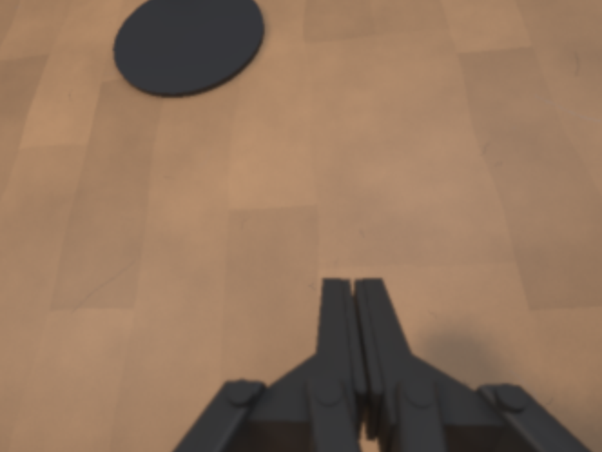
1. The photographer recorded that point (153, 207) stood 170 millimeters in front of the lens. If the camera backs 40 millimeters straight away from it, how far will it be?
That would be 210 millimeters.
